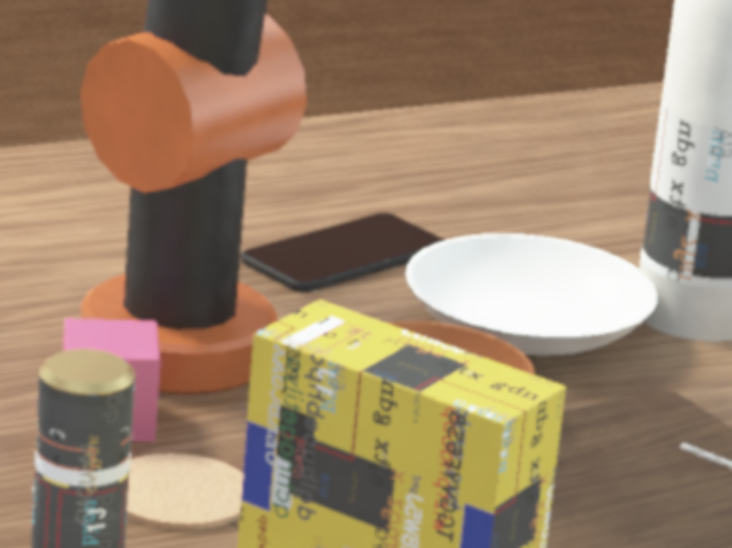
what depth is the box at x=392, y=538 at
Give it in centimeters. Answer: 163
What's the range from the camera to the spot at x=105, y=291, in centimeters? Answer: 211
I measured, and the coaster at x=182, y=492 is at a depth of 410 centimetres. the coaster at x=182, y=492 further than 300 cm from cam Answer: yes
